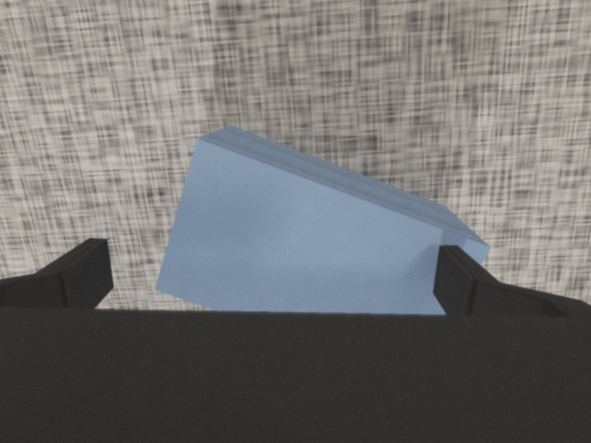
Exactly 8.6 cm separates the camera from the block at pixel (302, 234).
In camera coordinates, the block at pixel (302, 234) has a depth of 8.6 cm.
